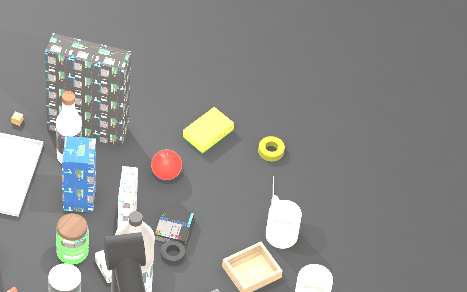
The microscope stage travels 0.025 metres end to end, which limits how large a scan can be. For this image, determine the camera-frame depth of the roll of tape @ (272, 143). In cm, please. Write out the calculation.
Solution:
Physical size ≈ 6.2 cm
Edge pixels: (258, 147), (283, 150)
Size in pixels = √((283 − 258)² + (150 − 147)²) = 25 px
Focal length ≈ 1730 px
Distance = focal length × physical size ÷ size in pixels = 1730 × 6.2 ÷ 25 = 429.0 cm
